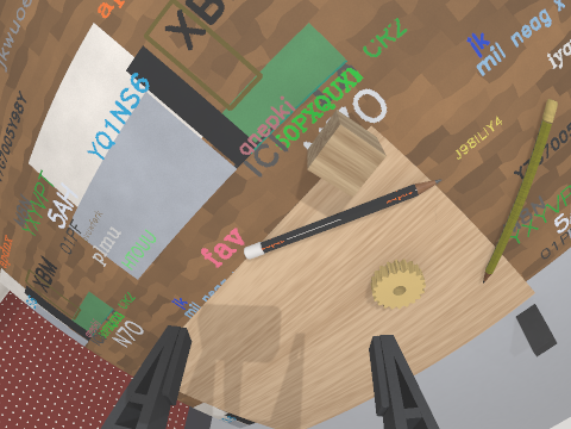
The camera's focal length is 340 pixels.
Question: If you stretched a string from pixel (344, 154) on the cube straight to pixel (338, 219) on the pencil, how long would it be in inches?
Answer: 2.1 in

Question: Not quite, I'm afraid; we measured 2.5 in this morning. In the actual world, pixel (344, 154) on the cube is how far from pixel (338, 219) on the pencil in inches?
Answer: 2.5 in

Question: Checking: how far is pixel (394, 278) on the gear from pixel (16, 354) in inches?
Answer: 25.8 in

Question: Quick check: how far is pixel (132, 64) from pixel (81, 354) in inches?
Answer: 24.2 in

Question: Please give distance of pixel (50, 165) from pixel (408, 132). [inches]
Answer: 11.1 in

